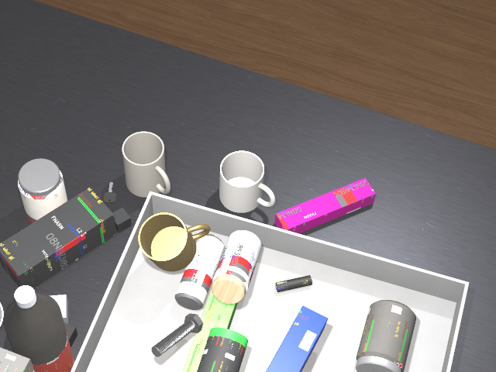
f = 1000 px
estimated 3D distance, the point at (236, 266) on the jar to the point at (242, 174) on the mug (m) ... 0.3
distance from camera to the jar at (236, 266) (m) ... 1.7
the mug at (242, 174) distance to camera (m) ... 2
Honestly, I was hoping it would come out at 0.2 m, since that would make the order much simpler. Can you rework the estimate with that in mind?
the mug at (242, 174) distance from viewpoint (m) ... 2
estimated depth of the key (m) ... 1.9
